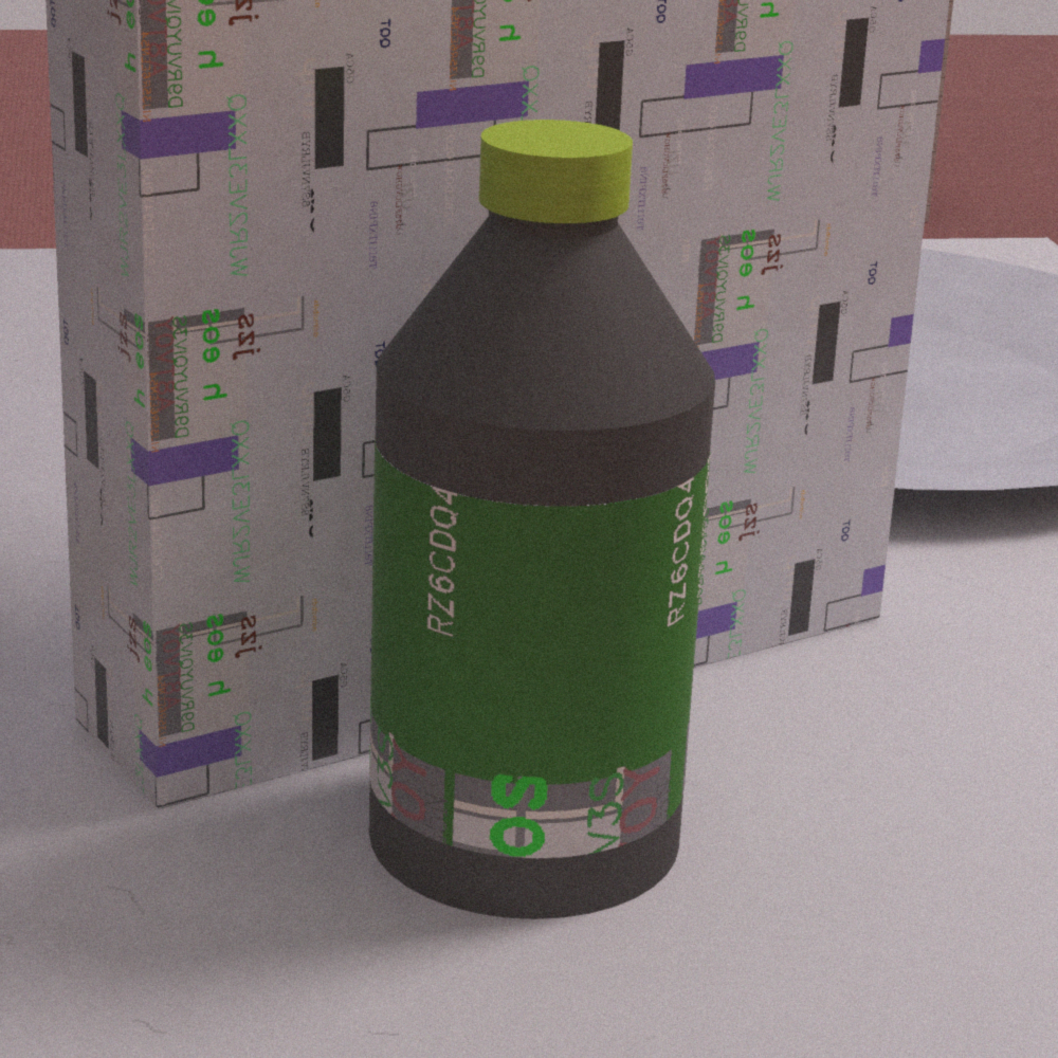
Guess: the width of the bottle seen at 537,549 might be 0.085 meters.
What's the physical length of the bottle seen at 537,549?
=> approximately 0.166 meters
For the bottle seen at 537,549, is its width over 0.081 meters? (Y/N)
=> N
